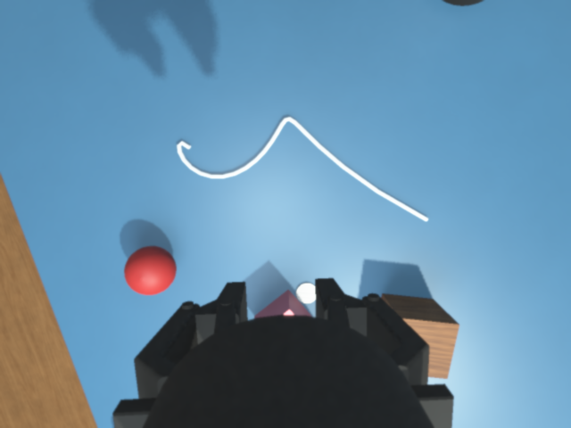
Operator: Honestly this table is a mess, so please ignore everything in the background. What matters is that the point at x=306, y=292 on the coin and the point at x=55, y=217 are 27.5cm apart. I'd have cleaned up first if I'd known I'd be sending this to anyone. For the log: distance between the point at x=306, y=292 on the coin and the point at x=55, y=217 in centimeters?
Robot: 27.5cm
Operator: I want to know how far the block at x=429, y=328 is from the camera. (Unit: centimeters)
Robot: 32.4cm
